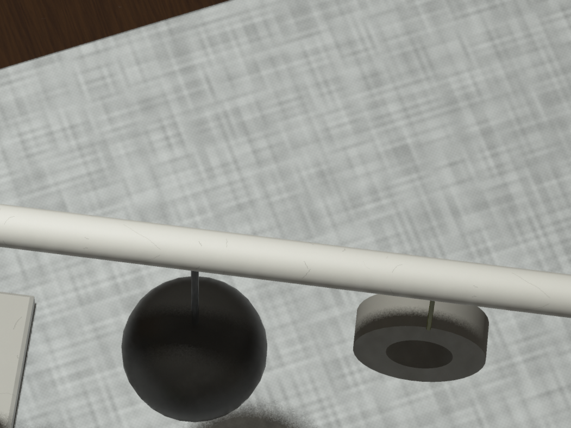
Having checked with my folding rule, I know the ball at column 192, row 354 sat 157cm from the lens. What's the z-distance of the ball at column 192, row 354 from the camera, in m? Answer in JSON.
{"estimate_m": 1.57}
